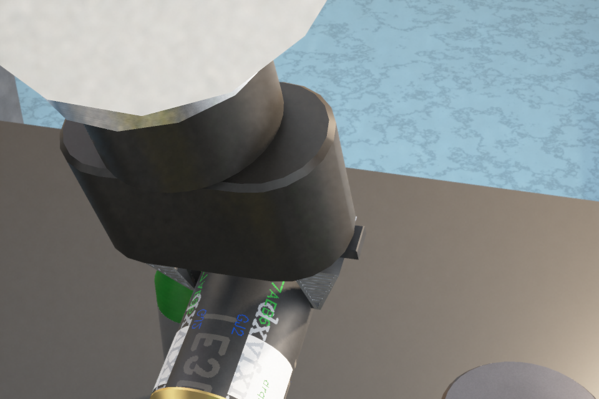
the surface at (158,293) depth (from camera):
52.3 centimeters.
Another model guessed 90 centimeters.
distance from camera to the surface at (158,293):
52.3 centimeters.
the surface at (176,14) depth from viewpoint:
22.1 centimeters.
